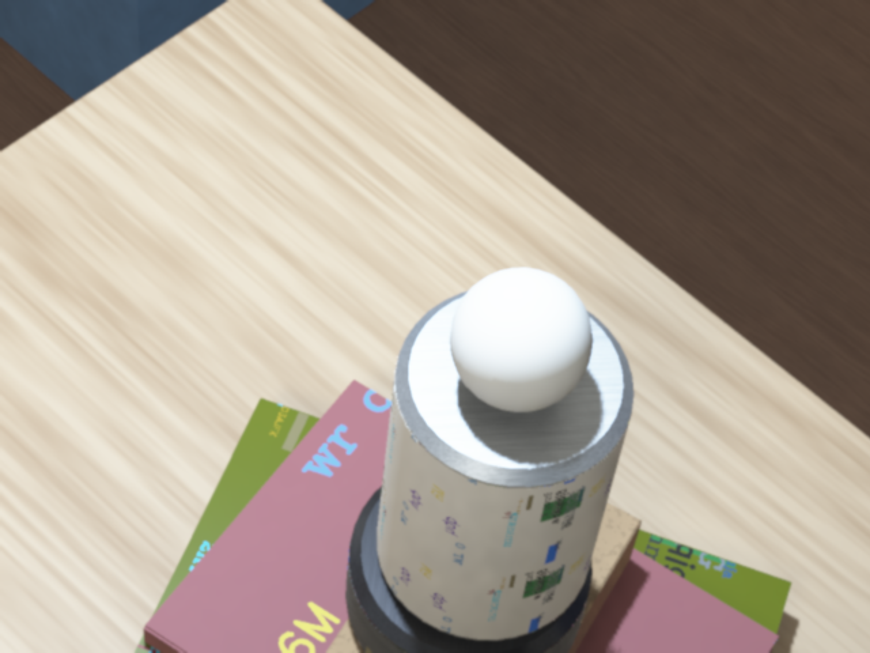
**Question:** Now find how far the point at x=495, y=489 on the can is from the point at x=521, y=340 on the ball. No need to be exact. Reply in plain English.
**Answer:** That's roughly 0.05 m.

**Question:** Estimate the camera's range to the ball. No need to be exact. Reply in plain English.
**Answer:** Depth: 0.64 m.

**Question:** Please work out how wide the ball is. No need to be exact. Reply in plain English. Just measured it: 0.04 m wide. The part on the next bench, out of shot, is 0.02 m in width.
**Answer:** 0.04 m wide.

